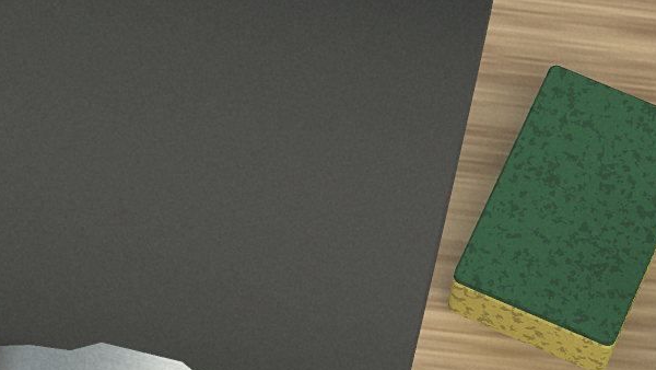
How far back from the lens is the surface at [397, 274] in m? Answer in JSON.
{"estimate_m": 0.558}
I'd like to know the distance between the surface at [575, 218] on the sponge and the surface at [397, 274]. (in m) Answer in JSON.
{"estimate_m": 0.693}
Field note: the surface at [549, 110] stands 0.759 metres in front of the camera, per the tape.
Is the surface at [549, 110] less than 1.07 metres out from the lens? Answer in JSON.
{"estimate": true}
